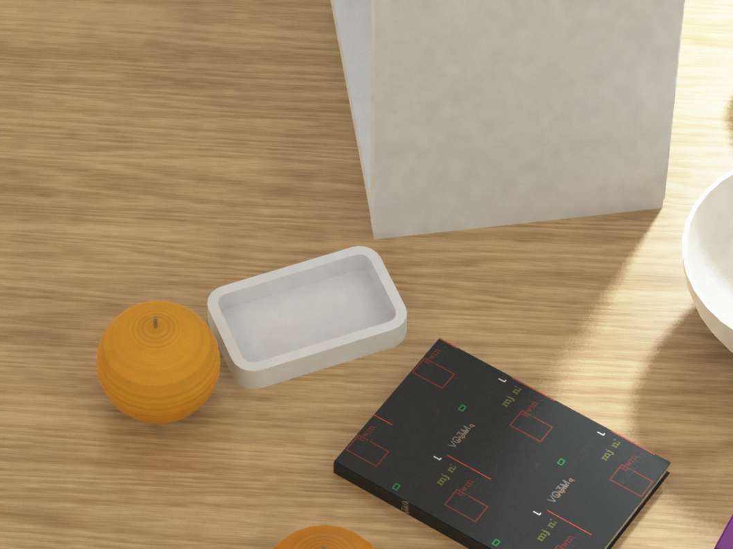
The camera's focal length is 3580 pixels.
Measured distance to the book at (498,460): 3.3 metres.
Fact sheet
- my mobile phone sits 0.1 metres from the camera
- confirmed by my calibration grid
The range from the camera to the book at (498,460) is 3.3 metres.
